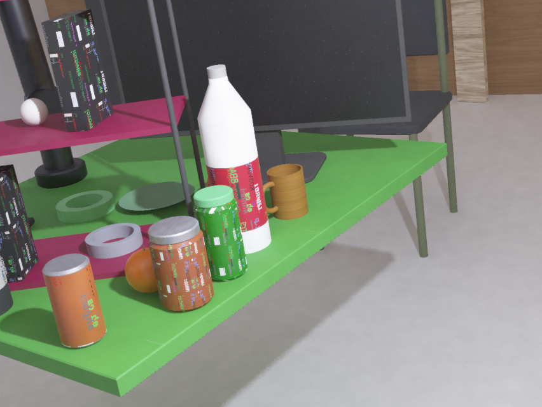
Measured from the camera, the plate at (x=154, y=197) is 176.3 centimeters away.
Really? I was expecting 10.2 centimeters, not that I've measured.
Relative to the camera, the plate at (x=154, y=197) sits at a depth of 176.3 centimeters.
